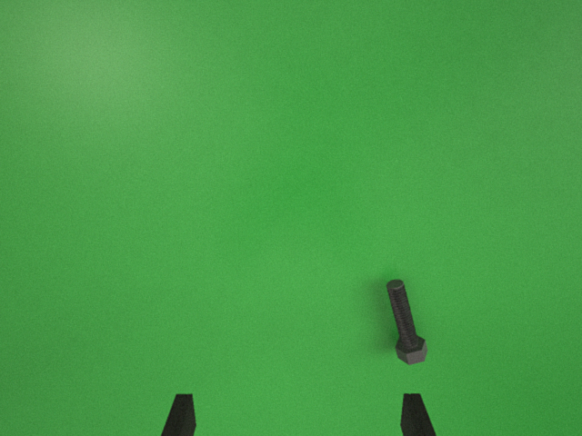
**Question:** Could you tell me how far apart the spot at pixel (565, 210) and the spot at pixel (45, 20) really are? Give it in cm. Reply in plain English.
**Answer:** It's about 22.1 centimeters.

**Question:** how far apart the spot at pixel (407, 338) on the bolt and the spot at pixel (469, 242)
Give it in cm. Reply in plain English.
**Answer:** They're about 5.1 centimeters apart.

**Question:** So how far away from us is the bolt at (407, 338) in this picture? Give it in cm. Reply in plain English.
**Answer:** I'd say 18.1 centimeters.

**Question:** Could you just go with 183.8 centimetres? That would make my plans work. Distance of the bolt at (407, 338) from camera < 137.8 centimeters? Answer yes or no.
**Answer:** Yes.

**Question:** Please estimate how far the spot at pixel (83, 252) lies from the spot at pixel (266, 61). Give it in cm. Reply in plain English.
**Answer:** Just about 11.5 centimeters.

